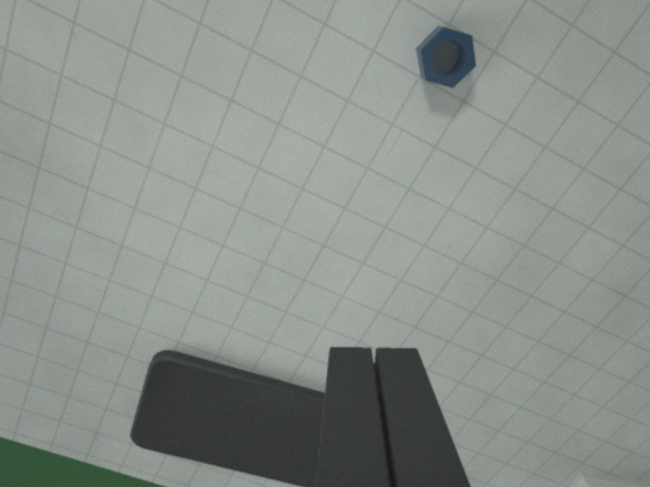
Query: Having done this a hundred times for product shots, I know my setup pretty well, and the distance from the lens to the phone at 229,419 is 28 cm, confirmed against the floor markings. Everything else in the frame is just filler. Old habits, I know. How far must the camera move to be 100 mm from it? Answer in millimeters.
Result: That would be 180 mm.
